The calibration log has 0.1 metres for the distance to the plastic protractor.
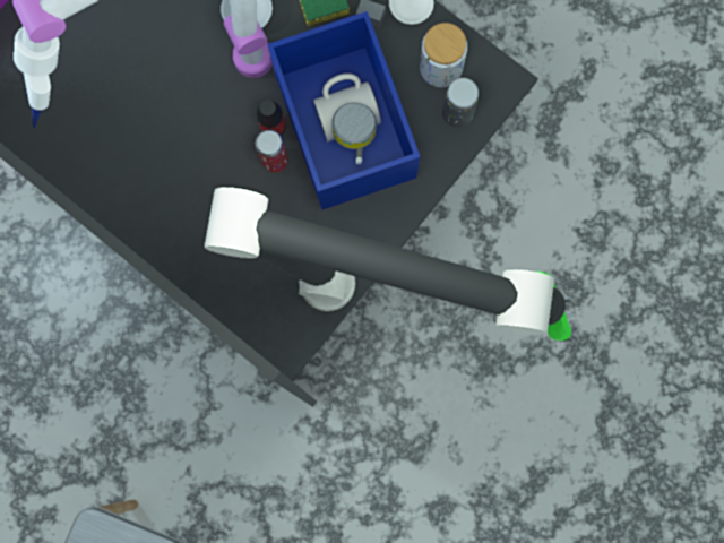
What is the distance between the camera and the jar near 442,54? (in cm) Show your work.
Physical span ≈ 8.3 cm
Endpoints: (421, 52), (464, 57)
Span in the image = √((464 − 421)² + (57 − 52)²) = 43 px
Focal length ≈ 1130 px
Depth = focal length × physical span ÷ span in the image = 1130 × 8.3 ÷ 43 = 218.1 cm
